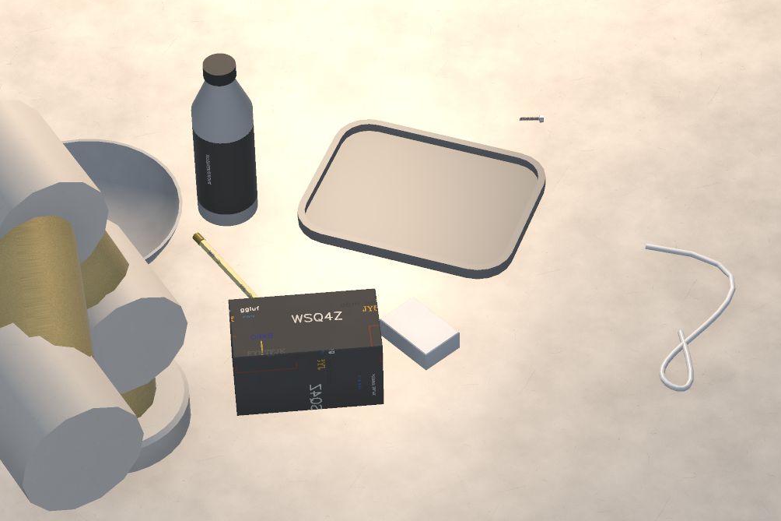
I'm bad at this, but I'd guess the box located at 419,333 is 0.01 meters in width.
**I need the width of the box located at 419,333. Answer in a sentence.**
In reality, the box located at 419,333 is 0.05 meters wide.

